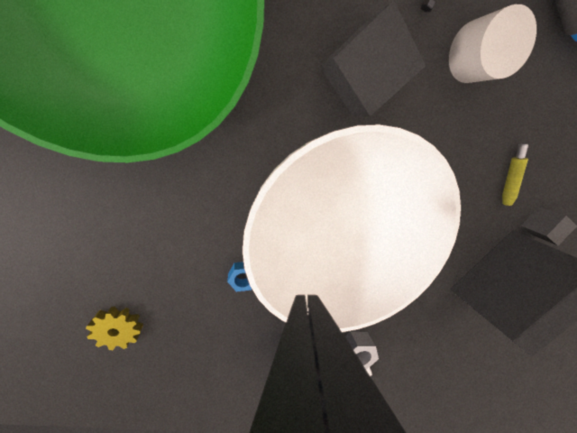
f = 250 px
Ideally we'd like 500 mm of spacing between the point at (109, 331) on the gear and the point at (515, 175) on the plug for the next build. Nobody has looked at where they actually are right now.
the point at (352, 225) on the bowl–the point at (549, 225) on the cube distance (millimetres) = 174
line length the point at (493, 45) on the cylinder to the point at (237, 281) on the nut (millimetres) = 219
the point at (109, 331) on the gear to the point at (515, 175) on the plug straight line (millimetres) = 334
